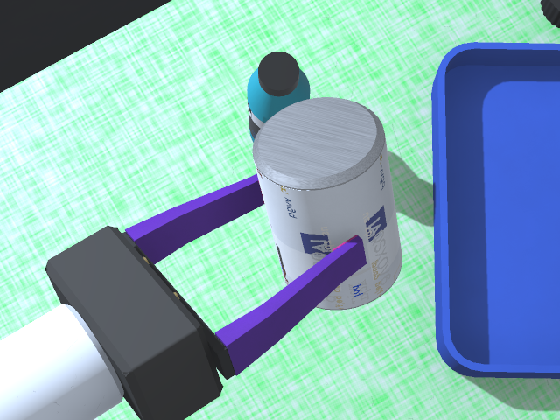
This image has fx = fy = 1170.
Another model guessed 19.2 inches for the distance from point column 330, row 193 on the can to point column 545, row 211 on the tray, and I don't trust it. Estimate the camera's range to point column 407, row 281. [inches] 37.1
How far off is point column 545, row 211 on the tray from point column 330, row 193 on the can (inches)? 15
